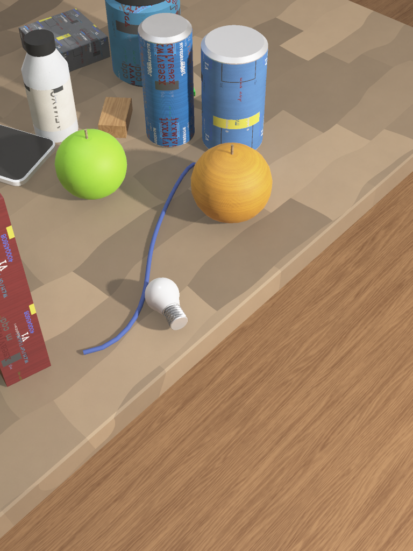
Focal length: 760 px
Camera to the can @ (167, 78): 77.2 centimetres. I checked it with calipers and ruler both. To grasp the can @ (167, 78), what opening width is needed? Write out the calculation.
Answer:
Depth = 77.2 cm (given)
Edge pixels: (142, 82), (193, 78)
Apparent size = √((193 - 142)² + (82 - 78)²) = 51 px
True size = depth · apparent size / focal length = 77.2 · 51 / 760 = 5.2 cm
